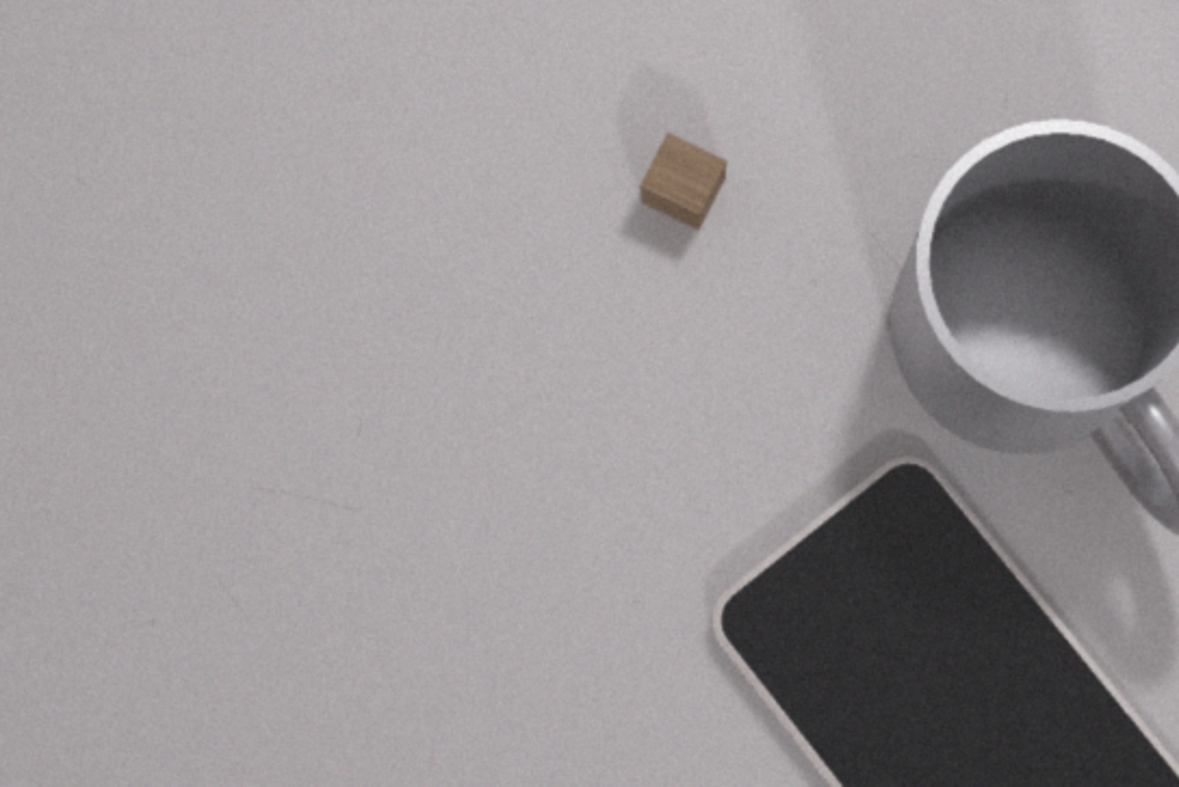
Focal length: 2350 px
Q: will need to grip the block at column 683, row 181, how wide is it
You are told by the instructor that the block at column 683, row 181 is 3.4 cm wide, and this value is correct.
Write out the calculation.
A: Actual size = 3.4 cm (from the question)
There's nothing to calculate: the width is 3.4 cm.
